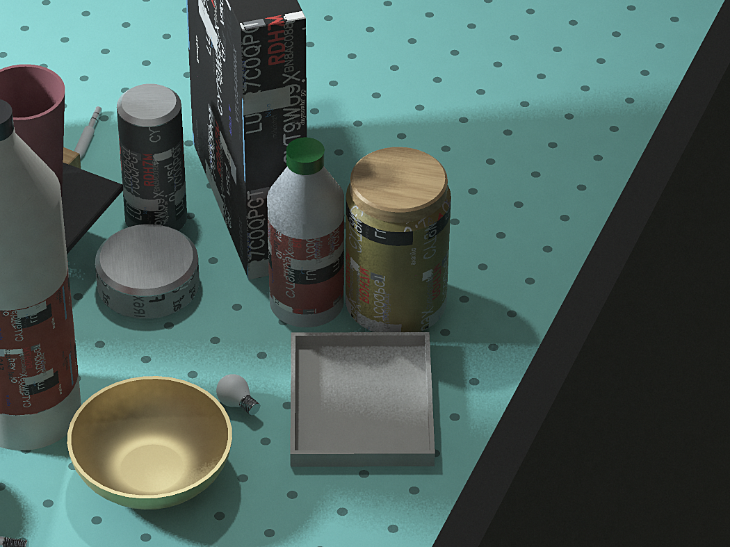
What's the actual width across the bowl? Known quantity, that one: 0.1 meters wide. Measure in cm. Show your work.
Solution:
True size ~ 10.0 cm, as given
No estimate is needed, so the answer is 10.0 cm.
